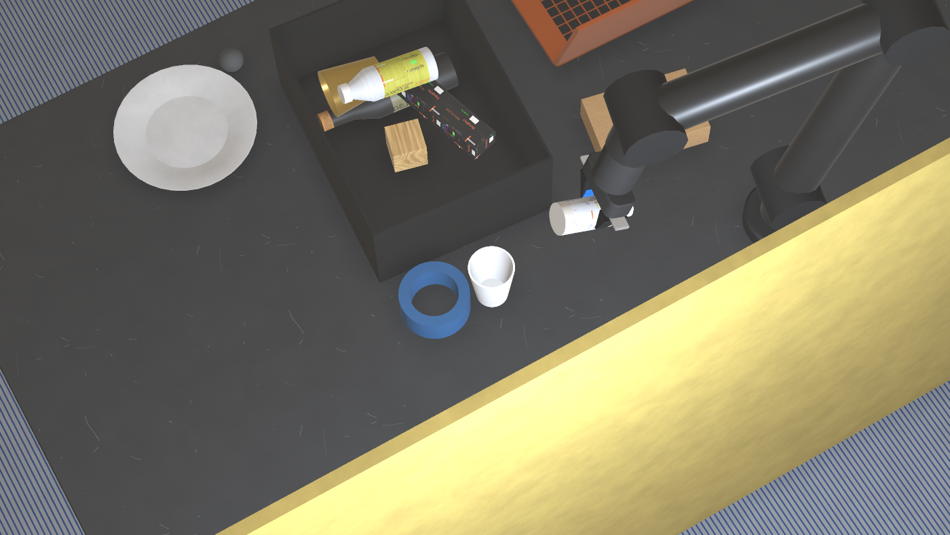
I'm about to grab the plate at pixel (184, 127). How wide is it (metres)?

0.23 m

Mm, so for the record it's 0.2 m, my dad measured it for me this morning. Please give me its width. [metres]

0.2 m

